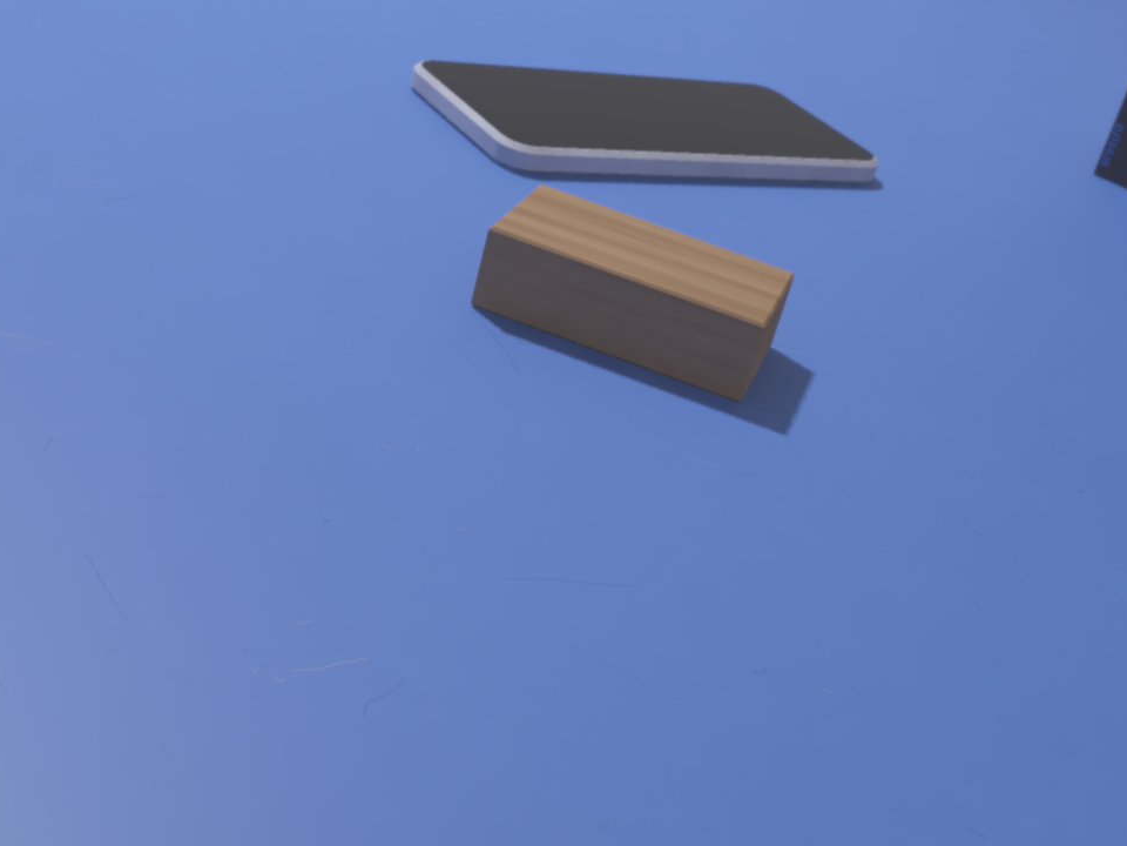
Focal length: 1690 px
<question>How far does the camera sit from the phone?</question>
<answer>around 529 mm</answer>
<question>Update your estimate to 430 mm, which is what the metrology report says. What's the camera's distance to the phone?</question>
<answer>430 mm</answer>
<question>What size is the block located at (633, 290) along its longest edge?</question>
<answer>around 57 mm</answer>
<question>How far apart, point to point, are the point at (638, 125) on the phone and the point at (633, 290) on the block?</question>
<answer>around 126 mm</answer>
